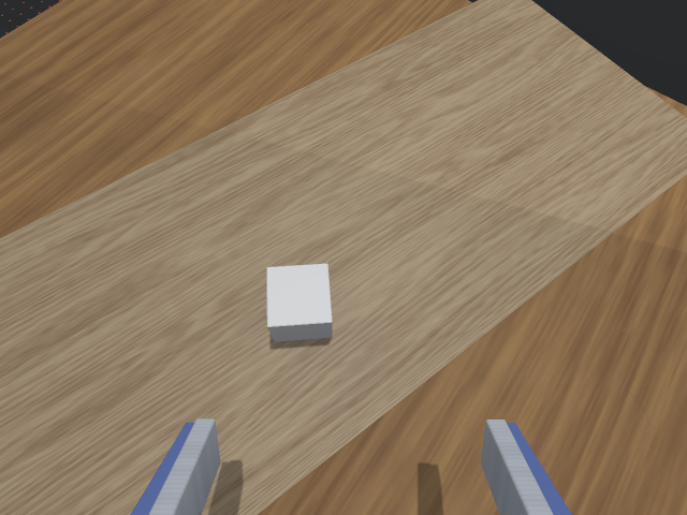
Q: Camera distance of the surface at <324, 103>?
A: It's 11.5 inches away.
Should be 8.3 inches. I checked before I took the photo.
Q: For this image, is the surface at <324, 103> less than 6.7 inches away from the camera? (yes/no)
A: no
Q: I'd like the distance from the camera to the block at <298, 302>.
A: That's 5.7 inches.
